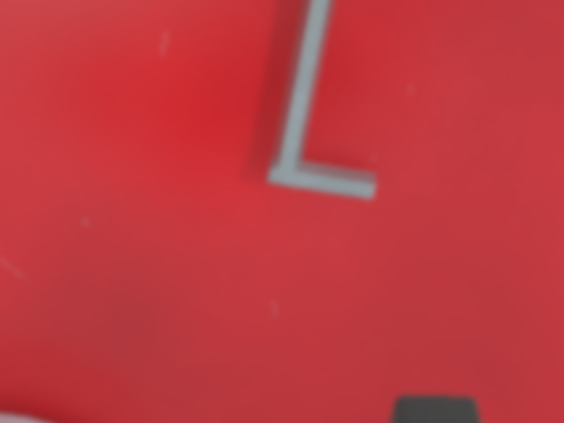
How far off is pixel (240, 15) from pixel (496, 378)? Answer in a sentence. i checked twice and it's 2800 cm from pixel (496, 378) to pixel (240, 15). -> It looks closer to 11 cm, so I'd double-check that 2800 cm.
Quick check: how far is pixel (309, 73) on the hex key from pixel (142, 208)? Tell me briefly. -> approx 5.1 cm
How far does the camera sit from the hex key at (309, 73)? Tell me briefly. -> 20.7 cm.
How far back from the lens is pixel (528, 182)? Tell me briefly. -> Looks like 22.5 cm.
